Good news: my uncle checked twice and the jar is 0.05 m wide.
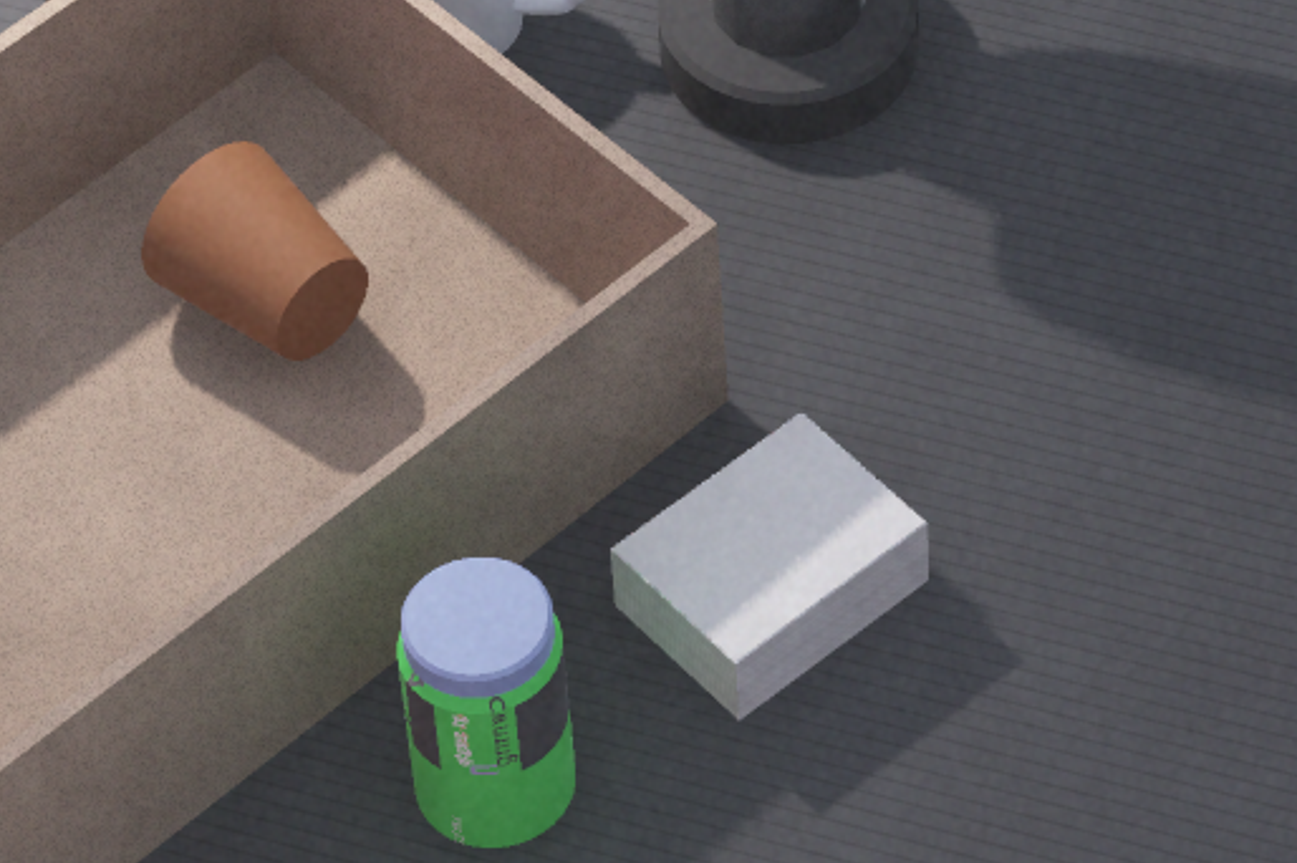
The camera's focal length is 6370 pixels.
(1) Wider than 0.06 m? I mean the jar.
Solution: No.
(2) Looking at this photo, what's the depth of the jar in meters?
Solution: 1.97 m.
